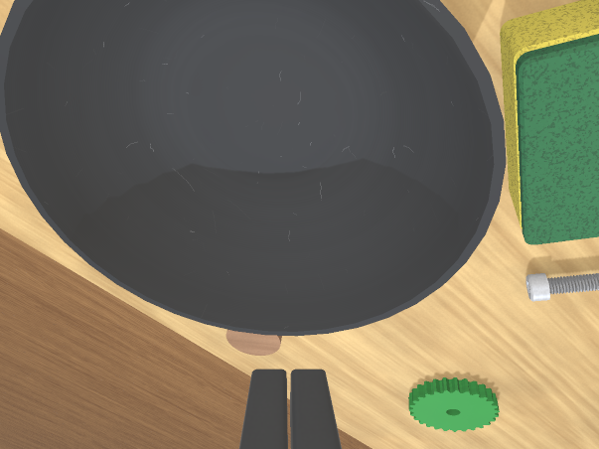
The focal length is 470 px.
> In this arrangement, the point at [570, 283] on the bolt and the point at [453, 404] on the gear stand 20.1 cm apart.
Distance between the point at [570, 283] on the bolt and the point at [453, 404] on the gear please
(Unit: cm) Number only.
20.1
